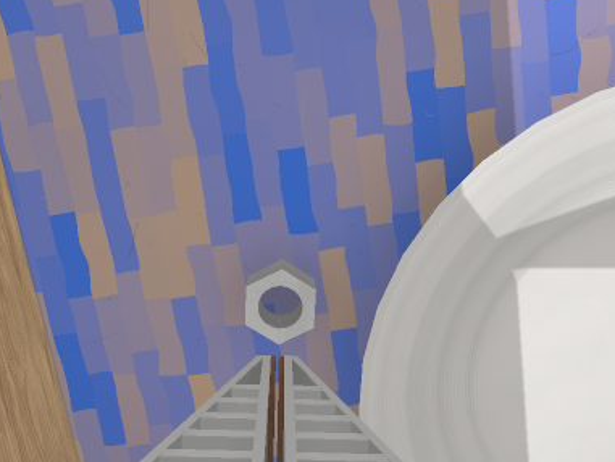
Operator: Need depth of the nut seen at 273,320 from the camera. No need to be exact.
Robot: The distance between the lens and the nut seen at 273,320 is 22 cm.
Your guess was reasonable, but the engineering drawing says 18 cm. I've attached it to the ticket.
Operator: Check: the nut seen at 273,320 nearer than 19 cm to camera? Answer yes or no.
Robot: yes
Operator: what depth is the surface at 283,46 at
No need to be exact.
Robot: The camera sees the surface at 283,46 at a depth of 17 cm.
